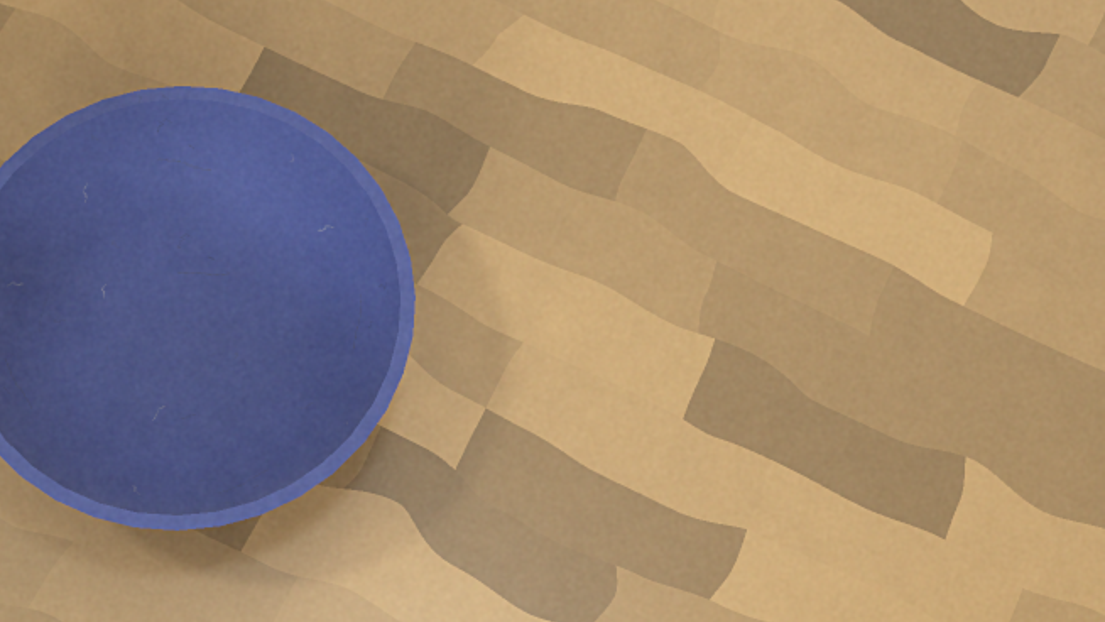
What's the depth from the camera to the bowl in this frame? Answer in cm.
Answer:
48.5
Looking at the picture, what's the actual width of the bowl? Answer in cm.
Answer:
9.5
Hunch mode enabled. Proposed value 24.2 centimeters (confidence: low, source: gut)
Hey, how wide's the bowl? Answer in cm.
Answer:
9.5
